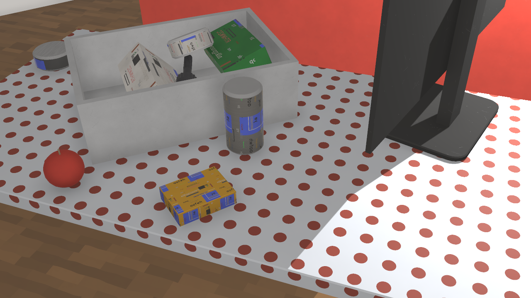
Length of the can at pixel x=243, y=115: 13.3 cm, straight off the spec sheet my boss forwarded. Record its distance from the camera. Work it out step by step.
Real size = 13.3 cm, as given
Endpoints: (241, 76), (245, 154)
Size in pixels = sqrt((245 - 241)^2 + (154 - 76)^2) = 78 px
Focal length: about 550 px
Depth = focal length * real size / size in pixels = 550 * 13.3 / 78 = 93.8 cm
